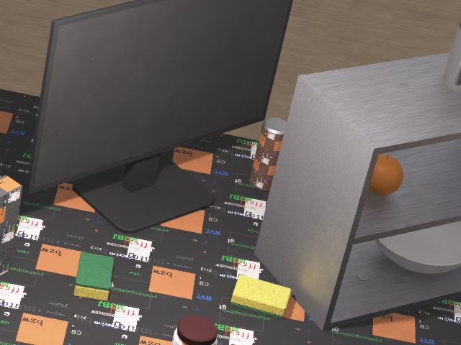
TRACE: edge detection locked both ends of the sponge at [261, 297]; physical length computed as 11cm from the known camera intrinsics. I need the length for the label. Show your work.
True size ≈ 11.0 cm (your figure)
No estimate is needed, so the answer is 11.0 cm.
